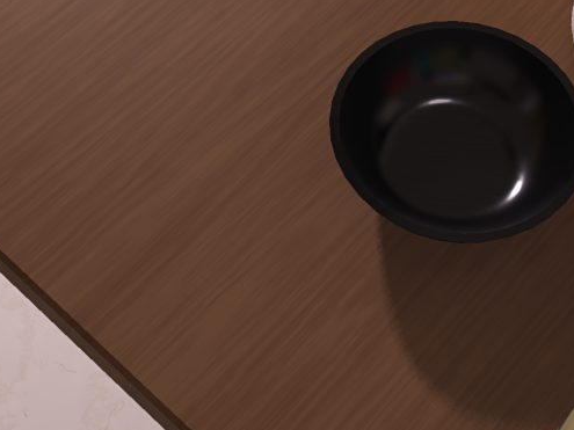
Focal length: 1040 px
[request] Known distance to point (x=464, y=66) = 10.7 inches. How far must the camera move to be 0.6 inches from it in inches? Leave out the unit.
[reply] 10.1
